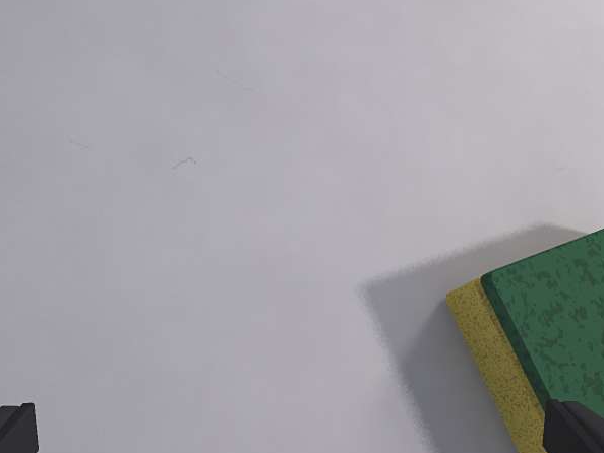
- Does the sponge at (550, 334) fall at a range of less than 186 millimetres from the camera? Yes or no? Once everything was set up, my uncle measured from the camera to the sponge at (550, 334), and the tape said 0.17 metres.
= Yes.
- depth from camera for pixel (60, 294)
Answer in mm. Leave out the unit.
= 141
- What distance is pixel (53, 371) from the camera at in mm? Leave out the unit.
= 134
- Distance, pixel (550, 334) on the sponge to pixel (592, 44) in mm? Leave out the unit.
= 181
